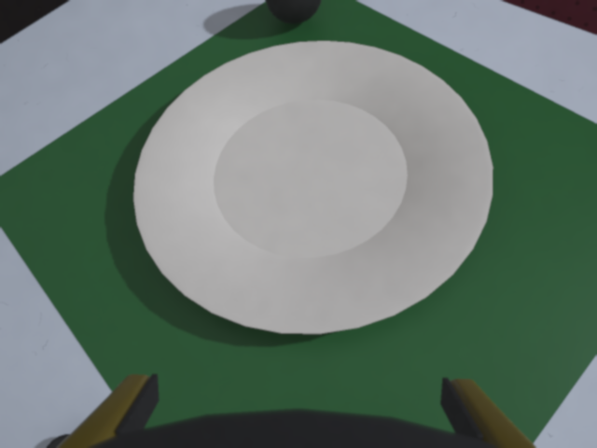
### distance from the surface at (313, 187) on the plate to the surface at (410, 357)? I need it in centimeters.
10.5 centimetres.

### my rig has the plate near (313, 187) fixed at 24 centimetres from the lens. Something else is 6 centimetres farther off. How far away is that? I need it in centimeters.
30 centimetres.

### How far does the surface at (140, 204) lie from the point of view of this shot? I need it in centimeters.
23.1 centimetres.

